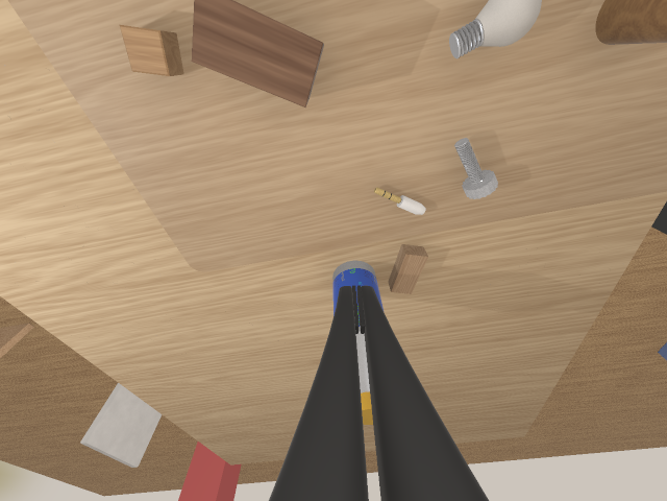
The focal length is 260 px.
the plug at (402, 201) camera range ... 26.7 cm
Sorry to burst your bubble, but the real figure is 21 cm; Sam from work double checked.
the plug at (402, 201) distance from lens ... 21 cm
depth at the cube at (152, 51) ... 14.2 cm
